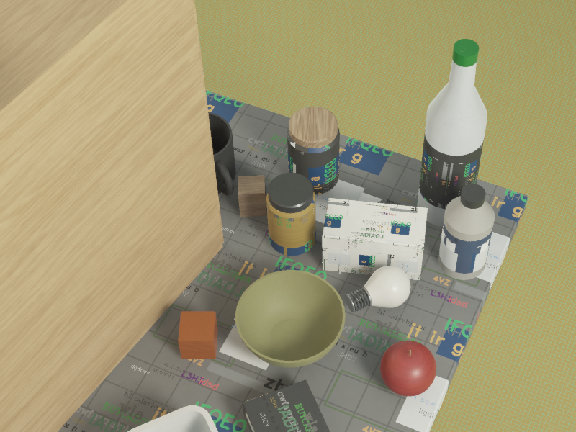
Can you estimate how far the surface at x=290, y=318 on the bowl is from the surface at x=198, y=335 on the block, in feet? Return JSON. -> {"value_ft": 0.4}
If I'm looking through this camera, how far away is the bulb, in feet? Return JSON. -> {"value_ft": 4.7}
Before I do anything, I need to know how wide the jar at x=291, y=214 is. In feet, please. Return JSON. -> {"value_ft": 0.2}
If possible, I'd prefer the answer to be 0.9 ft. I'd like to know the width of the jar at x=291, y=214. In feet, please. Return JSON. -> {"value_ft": 0.2}
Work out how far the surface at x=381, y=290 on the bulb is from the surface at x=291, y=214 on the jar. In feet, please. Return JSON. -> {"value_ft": 0.5}
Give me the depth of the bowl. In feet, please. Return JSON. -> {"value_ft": 4.8}
